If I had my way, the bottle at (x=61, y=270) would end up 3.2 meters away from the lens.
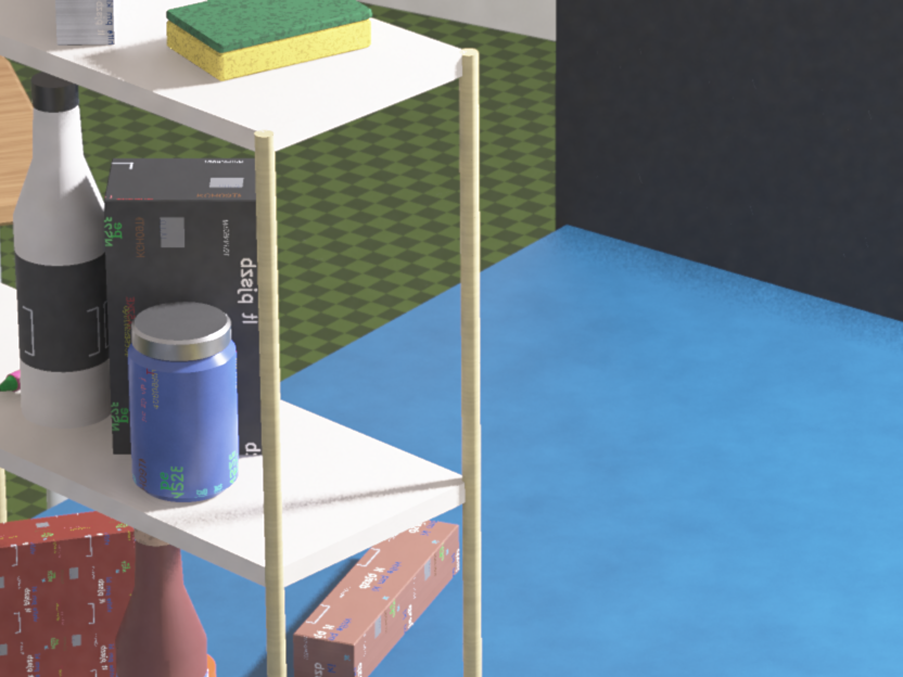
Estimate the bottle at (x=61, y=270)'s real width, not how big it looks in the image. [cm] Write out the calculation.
Distance ~ 359.5 cm
Edge pixels: (14, 251), (104, 248)
Apparent size = sqrt((104 - 14)**2 + (251 - 248)**2) = 90 px
Focal length ~ 5630 px
Physical size = distance * apparent size / focal length = 359.5 * 90 / 5630 = 5.7 cm
